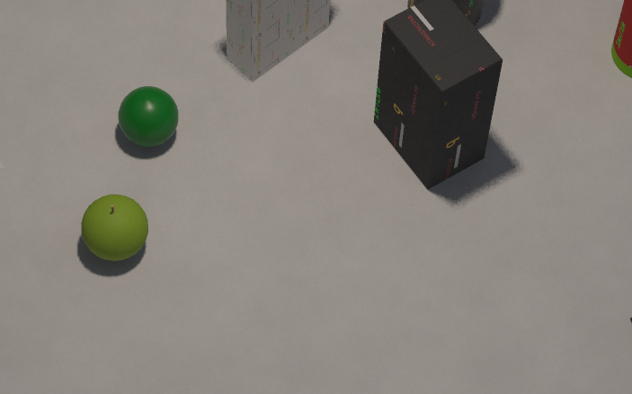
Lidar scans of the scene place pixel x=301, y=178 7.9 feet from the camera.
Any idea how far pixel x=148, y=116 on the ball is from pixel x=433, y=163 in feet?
About 1.1 feet
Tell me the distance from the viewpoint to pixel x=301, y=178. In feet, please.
7.9 feet
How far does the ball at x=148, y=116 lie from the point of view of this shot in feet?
About 7.8 feet
